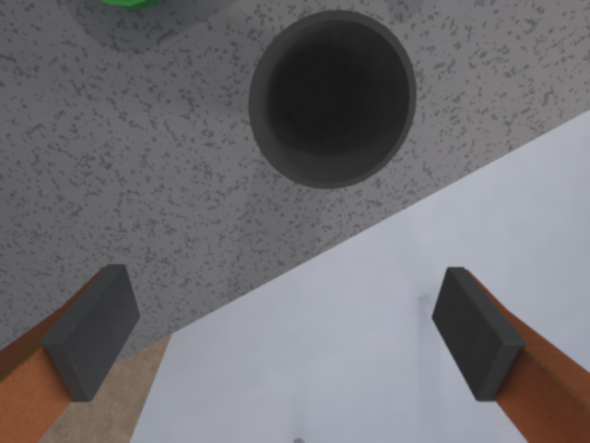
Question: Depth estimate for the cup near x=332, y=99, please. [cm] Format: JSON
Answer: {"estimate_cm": 22}

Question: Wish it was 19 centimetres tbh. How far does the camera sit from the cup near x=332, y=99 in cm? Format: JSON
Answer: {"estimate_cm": 22}

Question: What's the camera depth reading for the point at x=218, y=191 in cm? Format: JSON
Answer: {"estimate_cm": 25.3}

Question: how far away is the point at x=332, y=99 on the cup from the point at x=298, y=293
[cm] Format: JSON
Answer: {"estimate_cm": 138.6}

